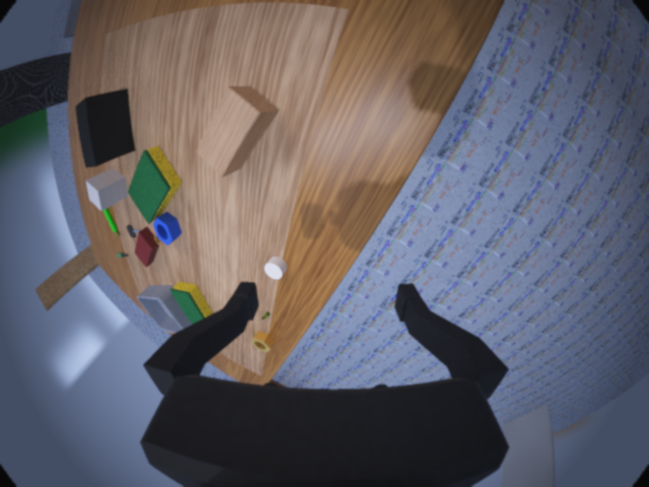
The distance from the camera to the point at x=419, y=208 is 90.9 cm.
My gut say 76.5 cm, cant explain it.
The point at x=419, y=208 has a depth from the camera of 90.9 cm.
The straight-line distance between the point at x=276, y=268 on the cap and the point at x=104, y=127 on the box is 29.2 cm.
